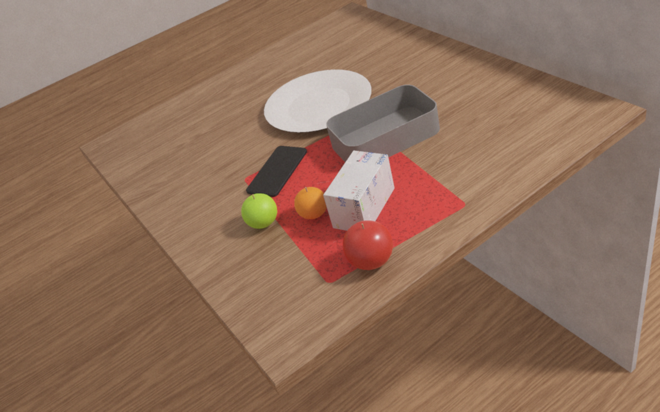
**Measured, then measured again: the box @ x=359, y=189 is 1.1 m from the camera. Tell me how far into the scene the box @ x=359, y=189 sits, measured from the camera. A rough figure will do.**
The depth is 1.1 m.

